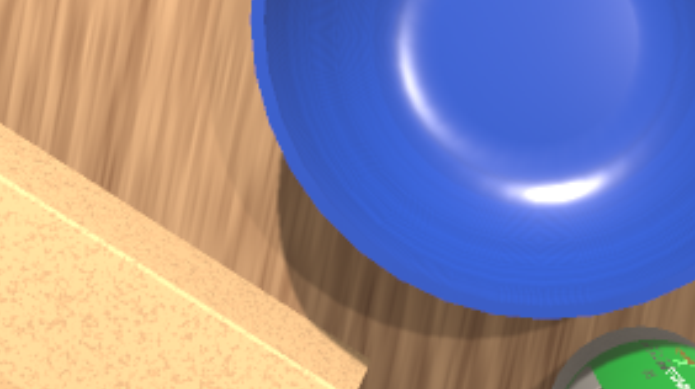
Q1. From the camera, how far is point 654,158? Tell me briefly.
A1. In camera coordinates, point 654,158 has a depth of 202 mm.

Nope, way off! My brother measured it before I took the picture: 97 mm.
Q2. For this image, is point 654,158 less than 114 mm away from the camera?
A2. yes

